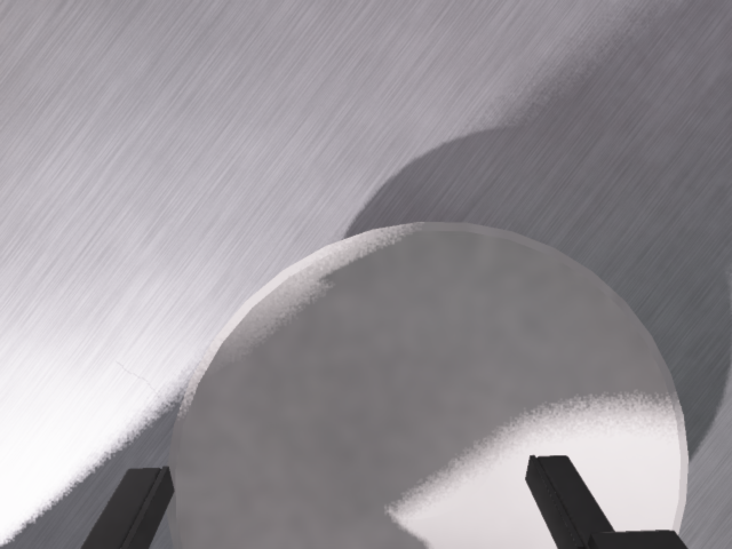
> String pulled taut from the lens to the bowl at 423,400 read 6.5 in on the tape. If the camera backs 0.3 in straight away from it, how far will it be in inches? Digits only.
6.8
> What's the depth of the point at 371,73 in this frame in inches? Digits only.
6.3
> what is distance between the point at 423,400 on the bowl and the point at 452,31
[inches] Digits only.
5.7
